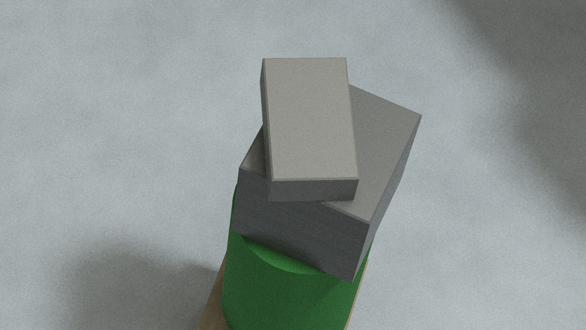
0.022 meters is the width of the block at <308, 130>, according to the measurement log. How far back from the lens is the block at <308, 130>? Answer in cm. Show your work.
Actual span ≈ 2.2 cm (as stated)
Opposite edges: (263, 132), (353, 125)
Apparent span = √((353 - 263)² + (132 - 125)²) = 90 px
Focal length ≈ 1370 px
Distance = focal length · actual span / apparent span = 1370 · 2.2 / 90 = 33.5 cm
